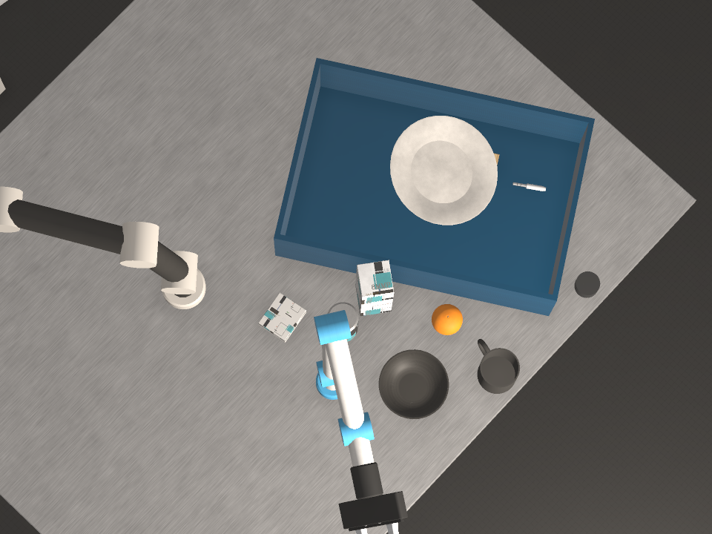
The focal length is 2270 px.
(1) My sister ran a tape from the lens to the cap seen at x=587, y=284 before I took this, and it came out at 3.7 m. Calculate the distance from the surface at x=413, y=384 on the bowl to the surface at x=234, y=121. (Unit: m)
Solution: ~0.5 m
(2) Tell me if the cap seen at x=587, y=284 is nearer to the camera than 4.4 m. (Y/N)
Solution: Y
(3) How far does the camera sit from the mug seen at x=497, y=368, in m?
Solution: ~3.7 m
